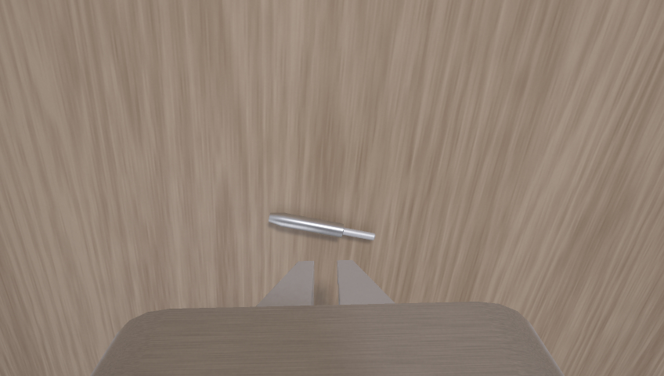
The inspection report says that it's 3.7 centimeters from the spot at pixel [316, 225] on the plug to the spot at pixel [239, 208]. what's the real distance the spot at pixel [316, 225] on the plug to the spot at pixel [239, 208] 3.7 centimeters.
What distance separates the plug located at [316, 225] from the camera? ~17 centimeters.
